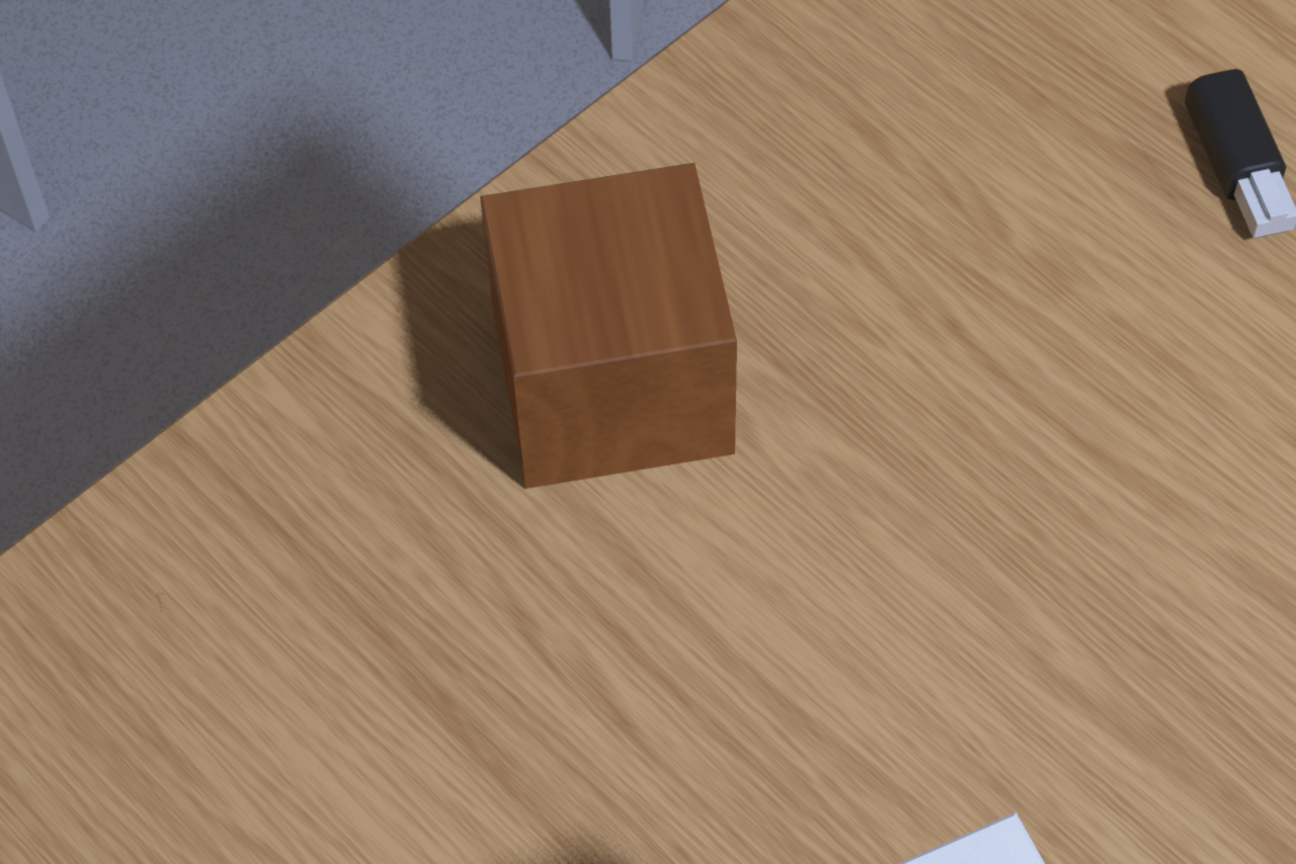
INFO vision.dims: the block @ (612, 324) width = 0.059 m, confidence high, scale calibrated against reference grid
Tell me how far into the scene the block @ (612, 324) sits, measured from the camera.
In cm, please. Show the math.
Physical size ≈ 5.9 cm (as stated)
Opposite edges: (499, 343), (728, 305)
Size in pixels = √((728 − 499)² + (343 − 305)²) = 232 px
Focal length ≈ 2800 px
Depth = focal length × physical size ÷ size in pixels = 2800 × 5.9 ÷ 232 = 71.2 cm
